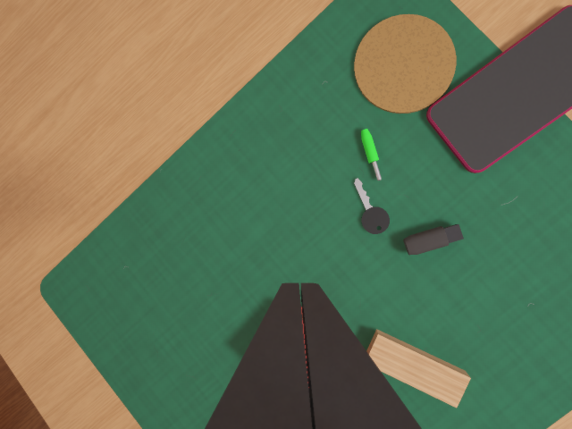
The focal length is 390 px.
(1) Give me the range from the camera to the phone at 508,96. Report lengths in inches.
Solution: 13
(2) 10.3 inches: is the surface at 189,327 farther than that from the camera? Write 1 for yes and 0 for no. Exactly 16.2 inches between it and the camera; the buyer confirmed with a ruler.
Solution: 1
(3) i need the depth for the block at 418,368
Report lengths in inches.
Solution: 14.1
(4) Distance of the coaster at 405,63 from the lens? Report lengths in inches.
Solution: 14.7
